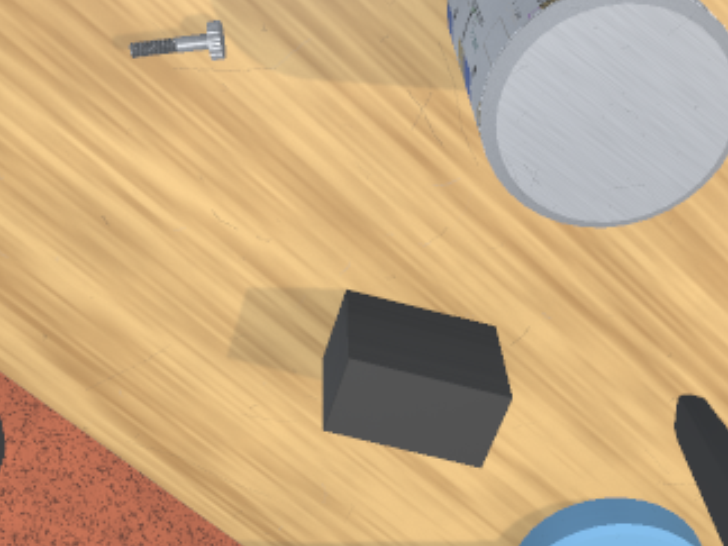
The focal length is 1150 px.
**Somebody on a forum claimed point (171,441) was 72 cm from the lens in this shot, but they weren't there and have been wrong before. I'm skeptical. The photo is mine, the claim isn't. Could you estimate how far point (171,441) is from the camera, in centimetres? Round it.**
It's 52 cm away.

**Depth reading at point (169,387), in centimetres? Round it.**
I'd estimate 50 cm.

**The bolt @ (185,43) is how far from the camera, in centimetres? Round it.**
41 cm, roughly.

